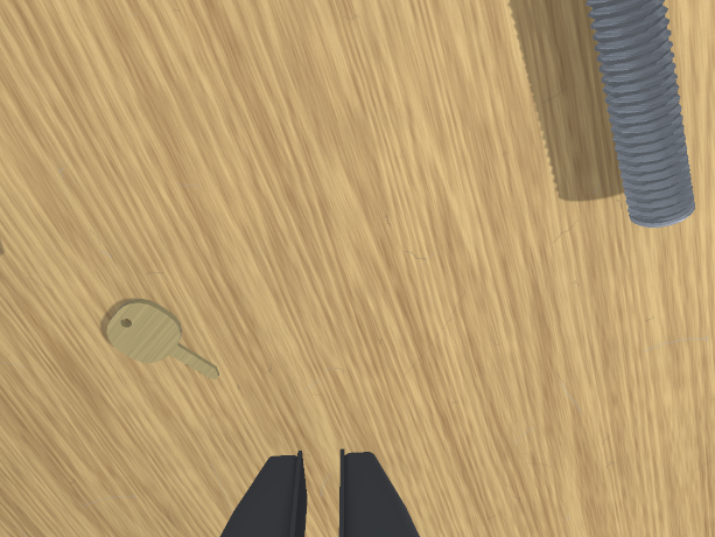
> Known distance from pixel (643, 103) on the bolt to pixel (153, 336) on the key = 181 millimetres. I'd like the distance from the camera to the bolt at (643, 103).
177 millimetres
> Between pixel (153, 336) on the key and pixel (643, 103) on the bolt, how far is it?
181 millimetres
